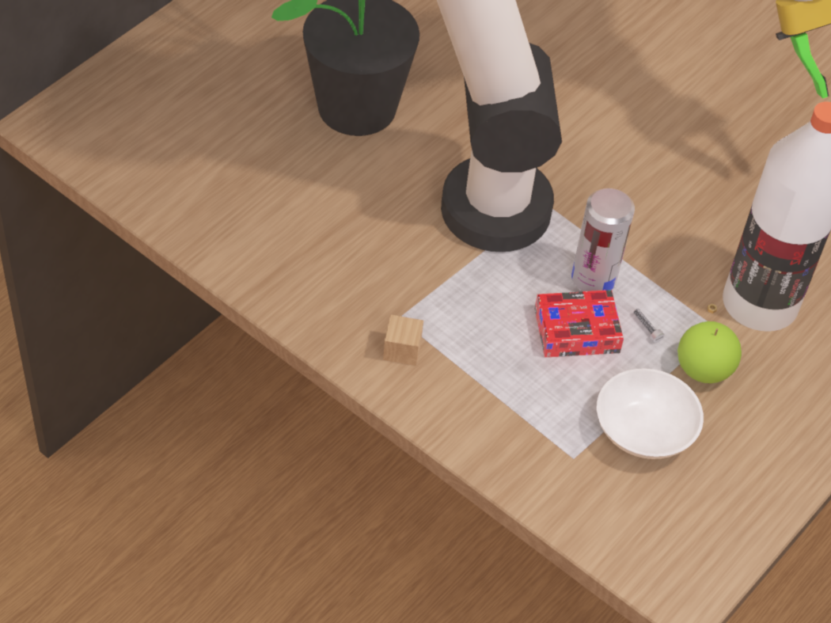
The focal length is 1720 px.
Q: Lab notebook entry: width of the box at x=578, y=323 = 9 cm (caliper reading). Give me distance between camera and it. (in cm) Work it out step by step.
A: Physical size ~ 9.0 cm (as stated)
Opposite edges: (538, 325), (619, 321)
Apparent size = sqrt((619 - 538)**2 + (325 - 321)**2) = 81 px
Depth = focal length * physical size / apparent size = 1720 * 9.0 / 81 = 191.1 cm
